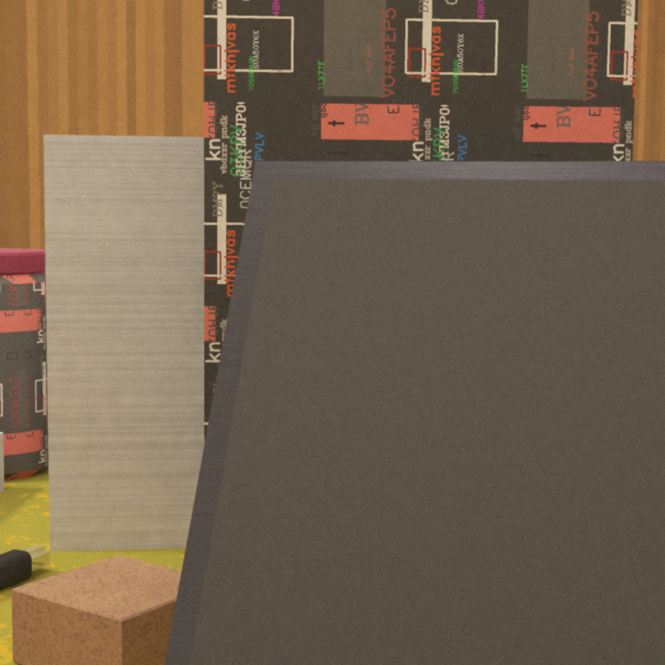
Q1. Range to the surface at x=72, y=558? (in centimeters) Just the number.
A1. 64.8

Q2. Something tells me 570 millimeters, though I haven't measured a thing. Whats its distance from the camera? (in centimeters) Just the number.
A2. 64.8

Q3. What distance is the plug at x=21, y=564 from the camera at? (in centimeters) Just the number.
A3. 60.3

